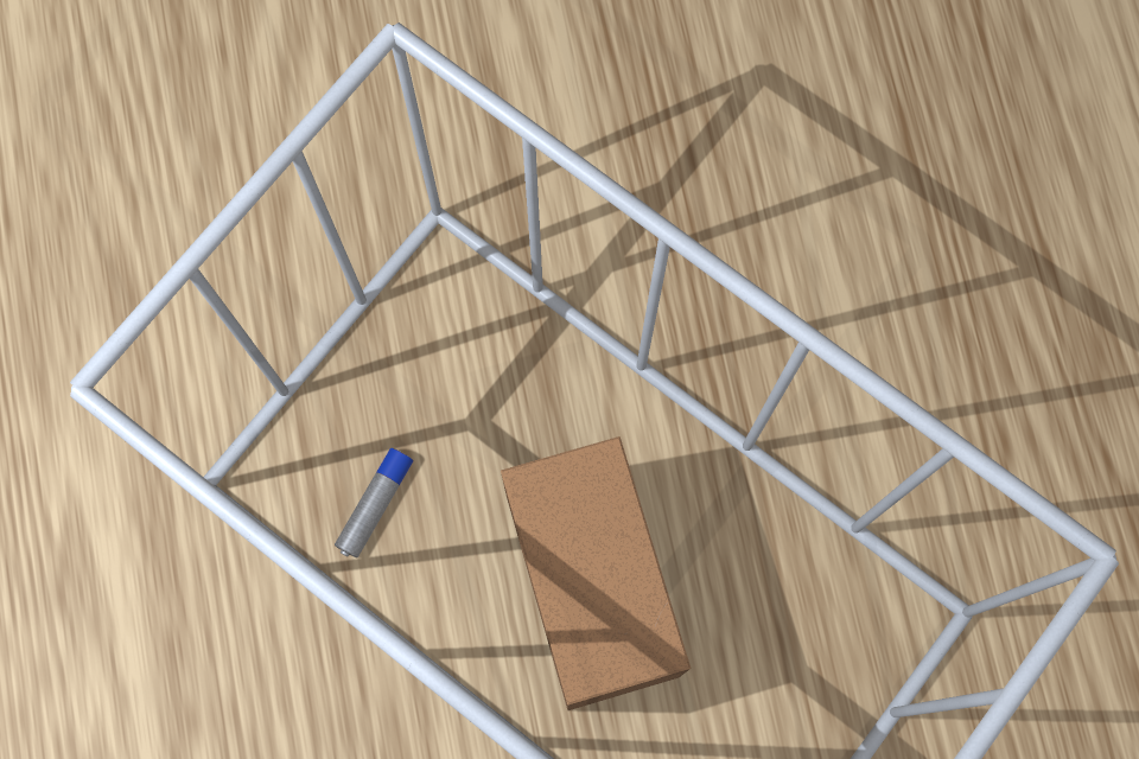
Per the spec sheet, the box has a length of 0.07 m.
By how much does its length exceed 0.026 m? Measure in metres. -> 0.044
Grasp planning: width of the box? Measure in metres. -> 0.036
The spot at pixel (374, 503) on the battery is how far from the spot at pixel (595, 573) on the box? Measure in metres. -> 0.085
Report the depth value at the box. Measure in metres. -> 0.448
